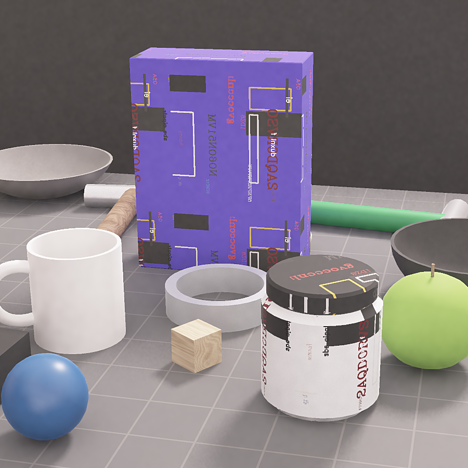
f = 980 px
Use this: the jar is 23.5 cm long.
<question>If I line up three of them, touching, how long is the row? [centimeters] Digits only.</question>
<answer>70.5</answer>
